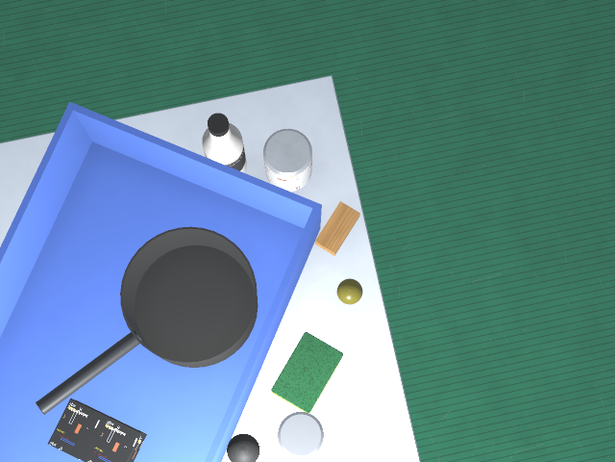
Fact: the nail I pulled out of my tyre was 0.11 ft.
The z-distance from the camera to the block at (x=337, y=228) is 6.2 ft.
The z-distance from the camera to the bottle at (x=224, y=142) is 5.8 ft.
